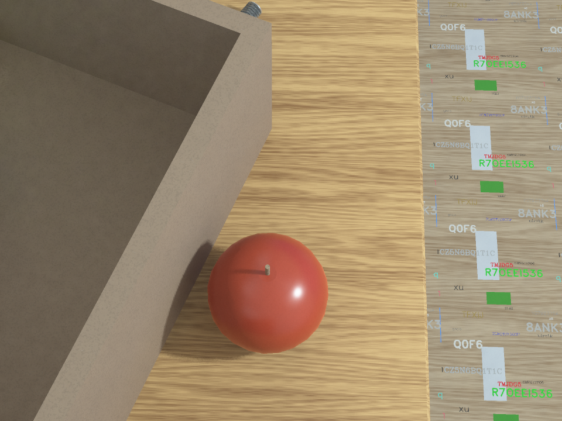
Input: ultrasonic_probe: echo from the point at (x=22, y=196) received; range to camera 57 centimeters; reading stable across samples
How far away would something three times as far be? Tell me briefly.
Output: That comes to 171 centimeters.
